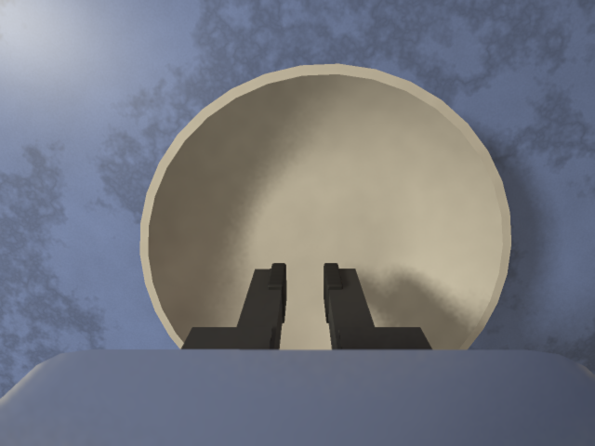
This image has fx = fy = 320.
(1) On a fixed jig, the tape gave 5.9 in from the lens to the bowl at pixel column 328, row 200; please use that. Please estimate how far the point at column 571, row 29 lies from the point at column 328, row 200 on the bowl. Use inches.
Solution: 4.8
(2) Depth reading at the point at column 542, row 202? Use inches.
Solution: 6
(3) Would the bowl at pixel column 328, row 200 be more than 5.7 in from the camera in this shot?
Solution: Yes
